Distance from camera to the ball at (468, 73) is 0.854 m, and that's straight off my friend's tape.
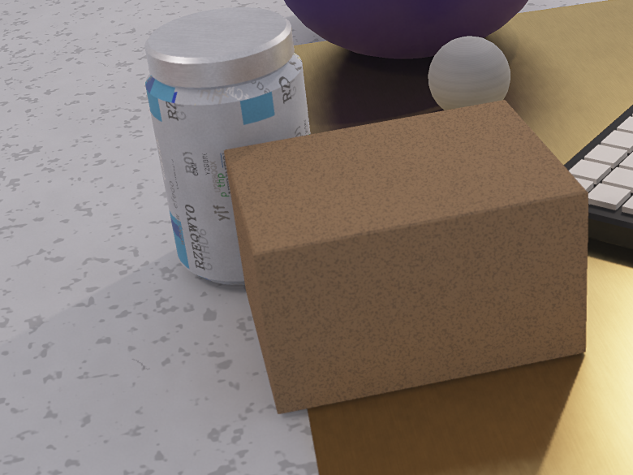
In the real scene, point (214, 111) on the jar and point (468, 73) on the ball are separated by 0.276 m, point to point.
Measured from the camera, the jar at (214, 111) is 0.647 m away.
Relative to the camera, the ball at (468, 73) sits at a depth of 0.854 m.
